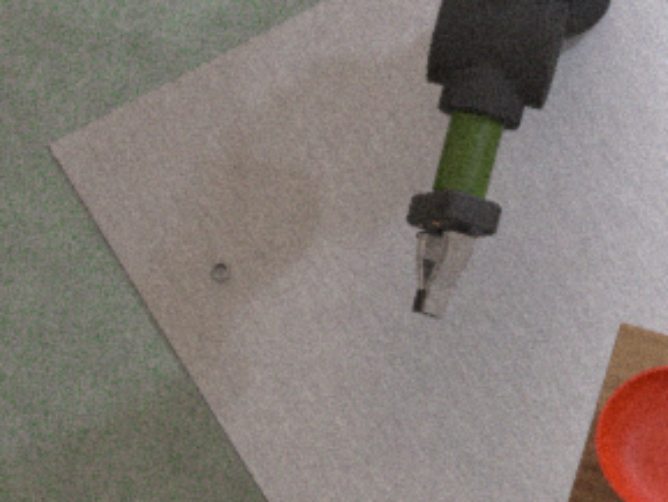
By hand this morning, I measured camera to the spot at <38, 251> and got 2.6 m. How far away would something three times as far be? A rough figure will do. It works out to 7.8 m.
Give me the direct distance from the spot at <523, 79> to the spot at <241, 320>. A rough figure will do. I get 0.3 m.
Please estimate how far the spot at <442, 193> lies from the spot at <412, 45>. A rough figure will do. Straight line: 0.3 m.
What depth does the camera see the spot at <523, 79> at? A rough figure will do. 1.8 m.
